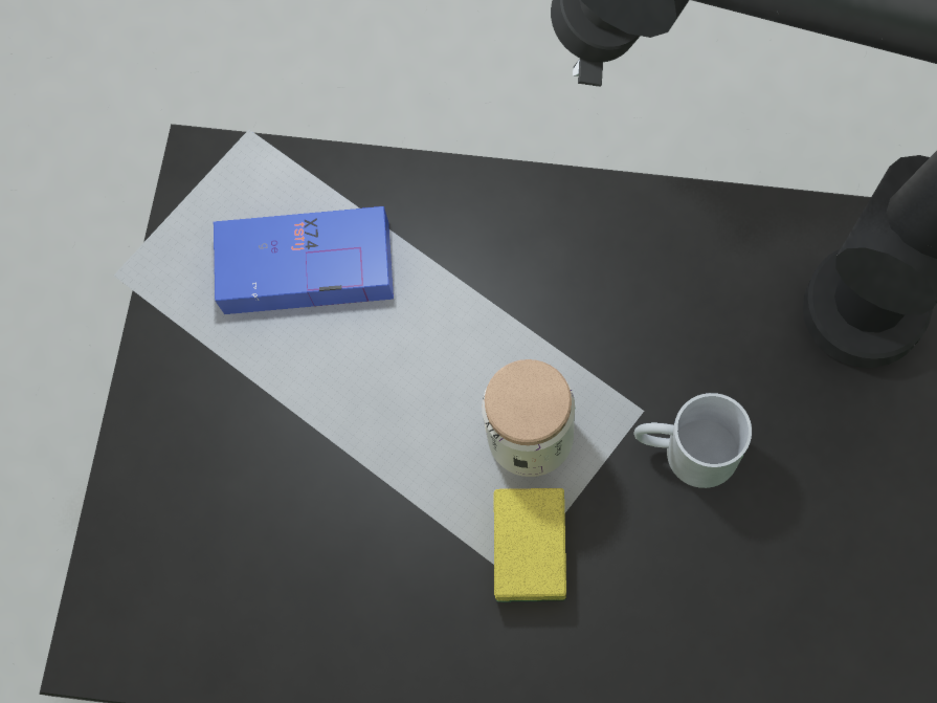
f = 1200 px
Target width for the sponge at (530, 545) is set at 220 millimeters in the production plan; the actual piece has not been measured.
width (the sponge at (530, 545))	68 millimeters
